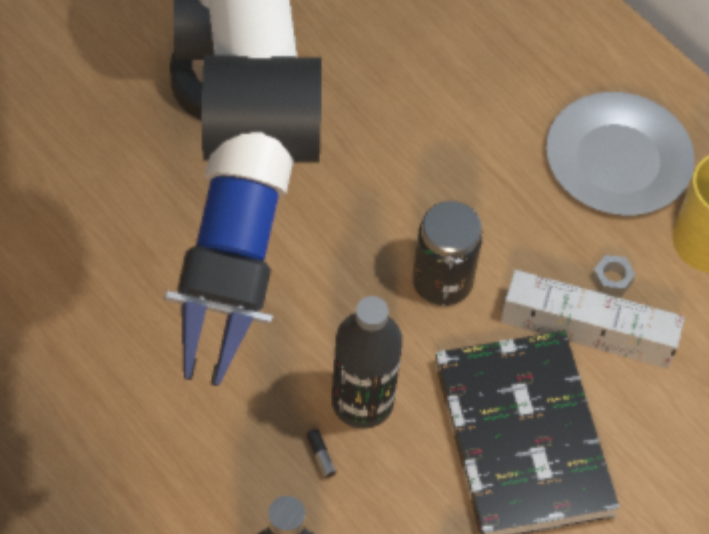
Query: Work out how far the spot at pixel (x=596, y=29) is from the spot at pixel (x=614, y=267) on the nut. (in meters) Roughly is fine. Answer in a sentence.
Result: Taking depth into account, the spot at pixel (x=614, y=267) on the nut and the spot at pixel (x=596, y=29) are 0.3 m apart.
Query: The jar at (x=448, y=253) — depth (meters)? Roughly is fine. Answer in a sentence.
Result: Along the camera's viewing axis, the jar at (x=448, y=253) is 1.8 m out.
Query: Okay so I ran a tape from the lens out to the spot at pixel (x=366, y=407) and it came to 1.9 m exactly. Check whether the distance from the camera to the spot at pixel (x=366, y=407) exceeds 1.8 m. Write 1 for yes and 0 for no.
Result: 1
